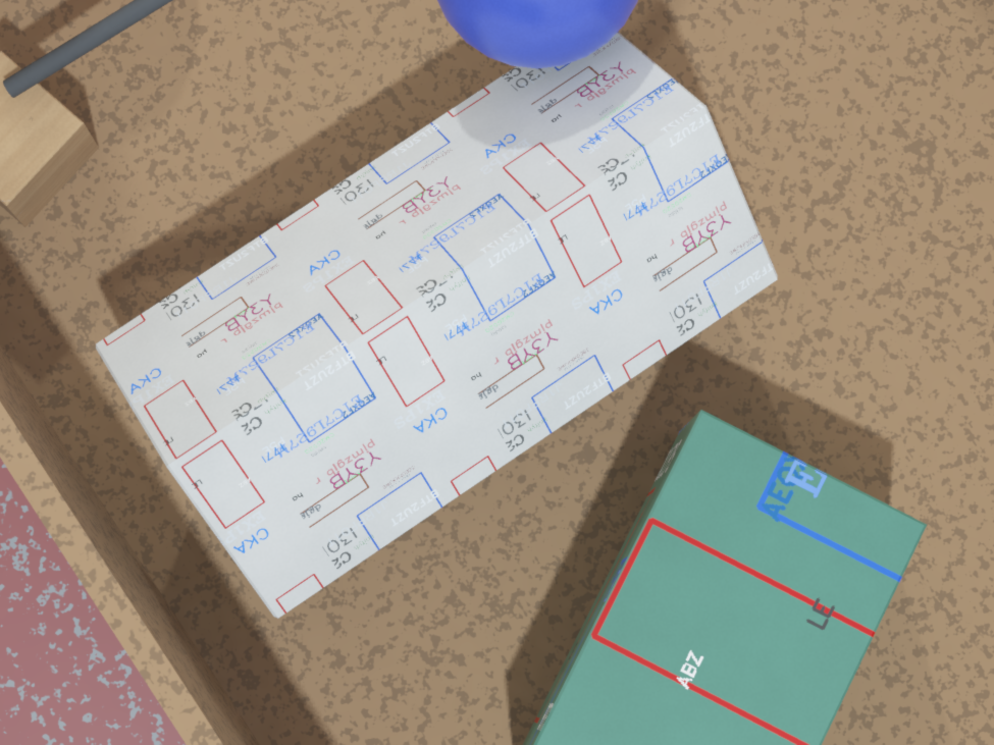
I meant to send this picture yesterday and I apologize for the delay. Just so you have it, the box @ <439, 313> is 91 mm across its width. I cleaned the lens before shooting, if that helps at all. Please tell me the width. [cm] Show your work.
Real size ≈ 9.1 cm (as stated)
So the width is 9.1 cm.
